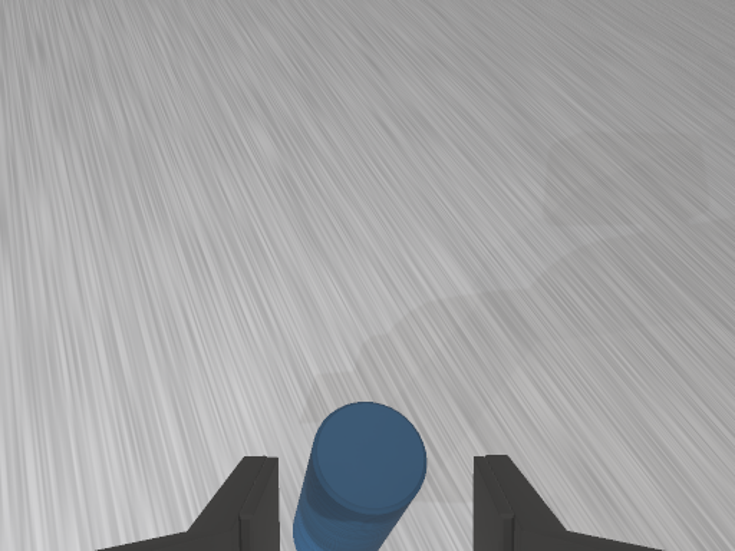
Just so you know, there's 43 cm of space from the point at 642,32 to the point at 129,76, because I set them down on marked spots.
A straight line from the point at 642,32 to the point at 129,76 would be 43 cm long.
